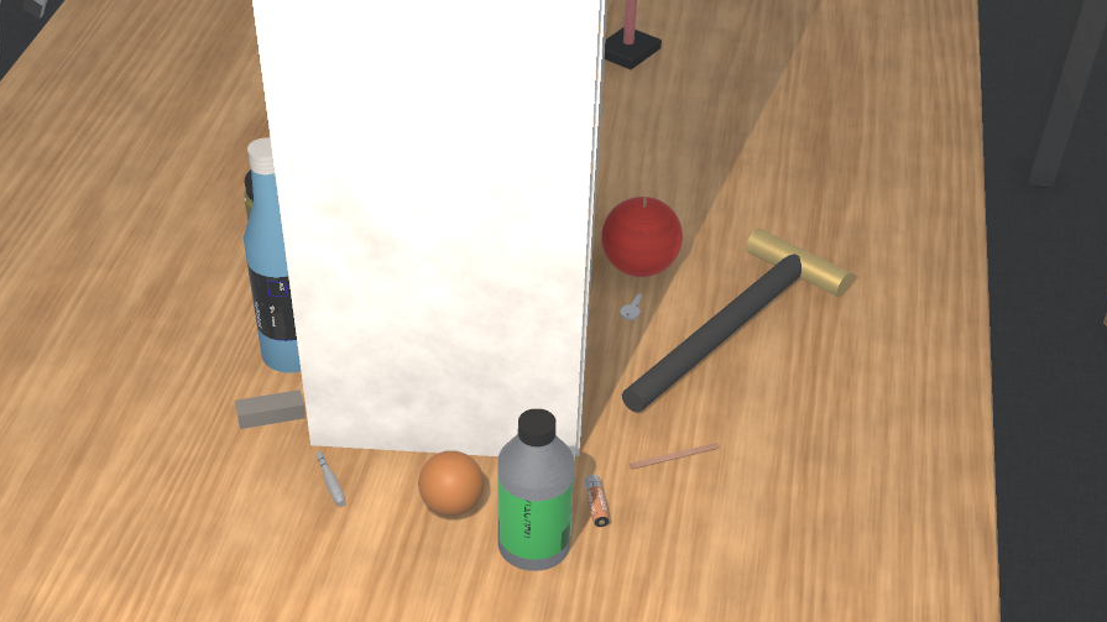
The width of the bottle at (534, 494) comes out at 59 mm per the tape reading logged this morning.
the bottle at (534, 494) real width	59 mm.
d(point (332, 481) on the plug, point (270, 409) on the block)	104 mm.
